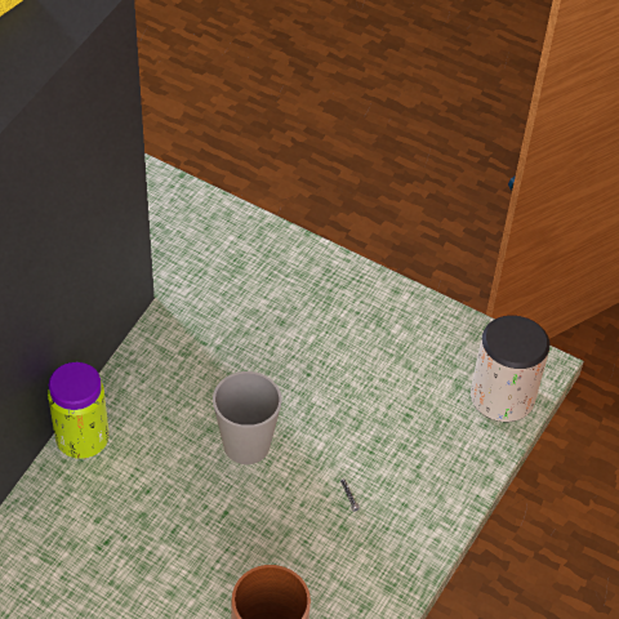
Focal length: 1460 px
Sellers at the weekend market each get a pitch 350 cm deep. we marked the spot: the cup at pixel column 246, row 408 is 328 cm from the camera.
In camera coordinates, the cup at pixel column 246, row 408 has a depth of 328 cm.
